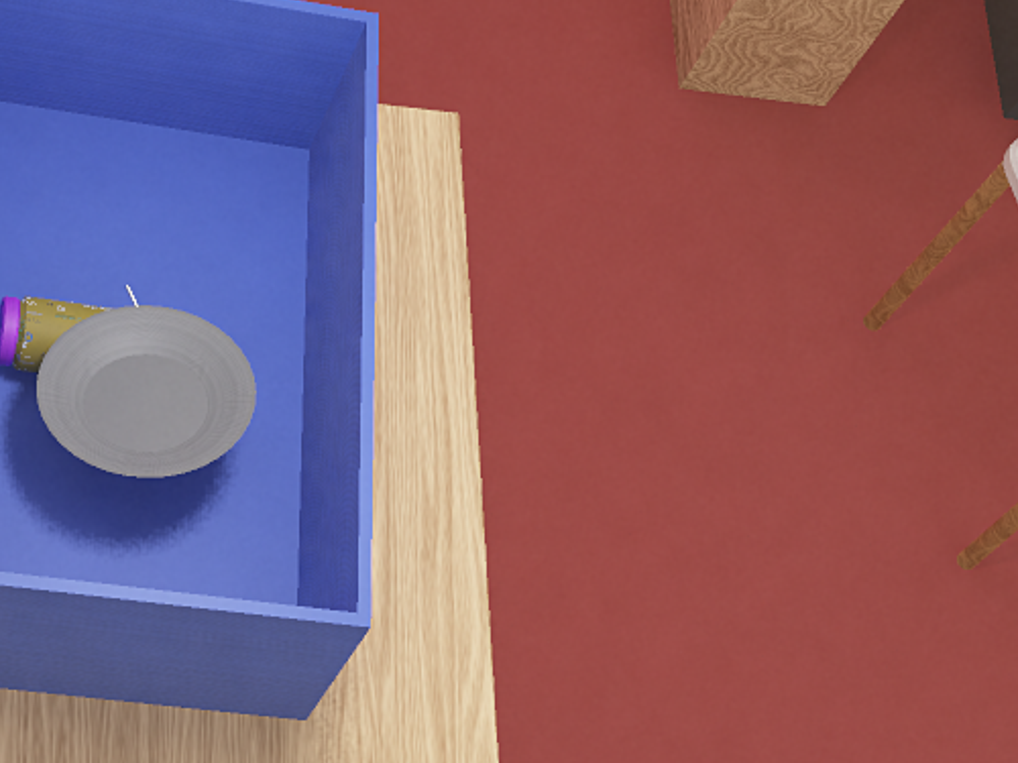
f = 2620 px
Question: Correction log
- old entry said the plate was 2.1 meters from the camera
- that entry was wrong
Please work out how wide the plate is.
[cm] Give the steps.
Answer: Distance from the camera ≈ 228.3 cm
Edges: (37, 391), (255, 391)
Size in the image = 255 - 37 = 218 px
Physical size = distance from the camera × size in the image / focal length = 228.3 × 218 / 2620 = 19.0 cm
